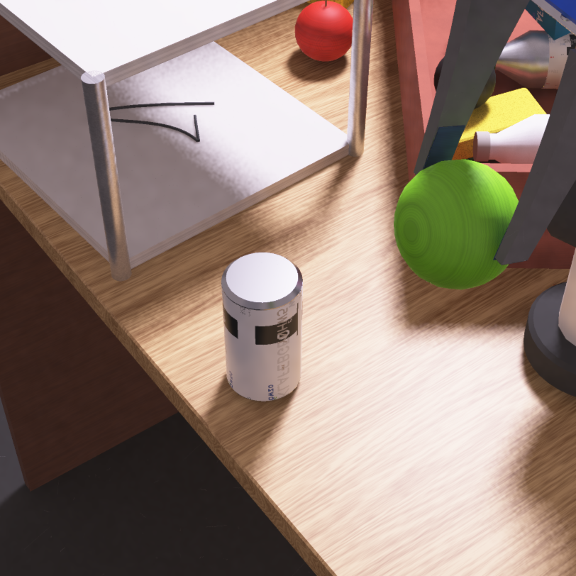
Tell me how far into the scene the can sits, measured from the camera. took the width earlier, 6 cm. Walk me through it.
Actual size ~ 6.0 cm (given)
Endpoints: (223, 327), (301, 327)
Size in pixels = 301 - 223 = 78 px
Focal length ~ 1100 px
Distance = focal length * actual size / size in pixels = 1100 * 6.0 / 78 = 84.6 cm
